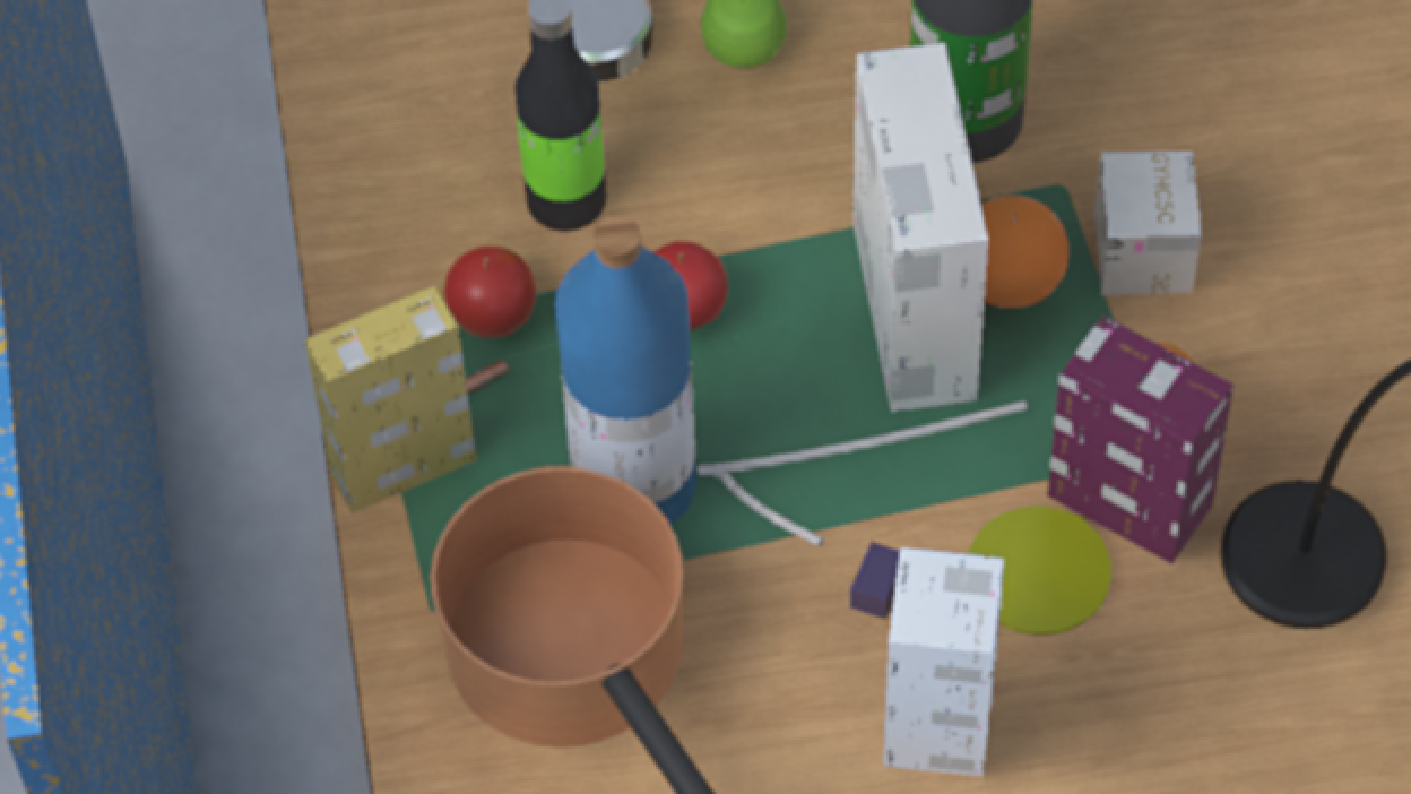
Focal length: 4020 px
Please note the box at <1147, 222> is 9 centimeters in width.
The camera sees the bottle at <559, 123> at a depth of 344 centimeters.
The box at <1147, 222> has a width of 9 centimeters.
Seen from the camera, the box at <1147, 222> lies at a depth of 348 centimeters.
